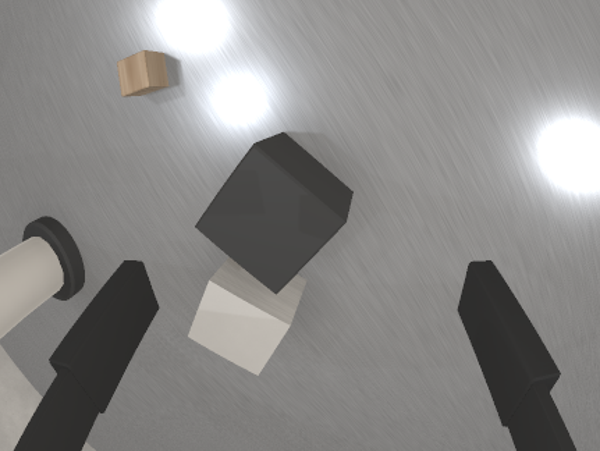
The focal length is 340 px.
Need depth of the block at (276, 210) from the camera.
171 millimeters

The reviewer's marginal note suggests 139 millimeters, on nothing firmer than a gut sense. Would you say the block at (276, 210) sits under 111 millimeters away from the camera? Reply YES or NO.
NO

